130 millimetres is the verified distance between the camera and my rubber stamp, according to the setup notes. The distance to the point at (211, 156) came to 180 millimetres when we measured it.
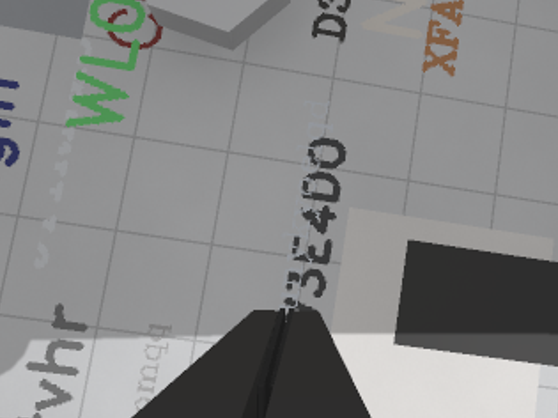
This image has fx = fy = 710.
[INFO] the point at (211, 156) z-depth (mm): 180
